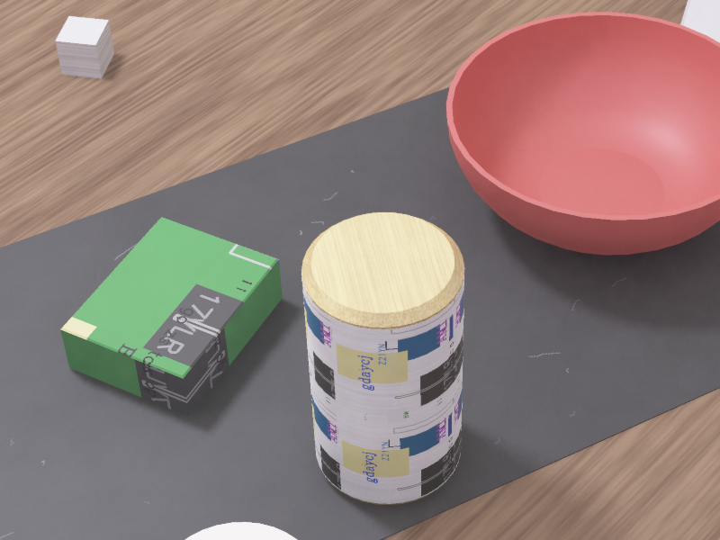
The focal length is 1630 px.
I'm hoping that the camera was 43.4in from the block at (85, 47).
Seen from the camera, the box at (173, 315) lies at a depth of 30.3in.
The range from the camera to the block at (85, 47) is 36.7in.
